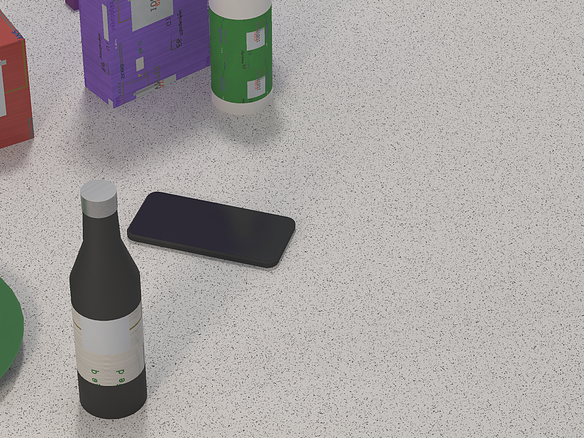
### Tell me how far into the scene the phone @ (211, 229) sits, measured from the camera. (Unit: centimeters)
210

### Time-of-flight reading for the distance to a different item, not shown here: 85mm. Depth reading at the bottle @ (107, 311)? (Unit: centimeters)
183

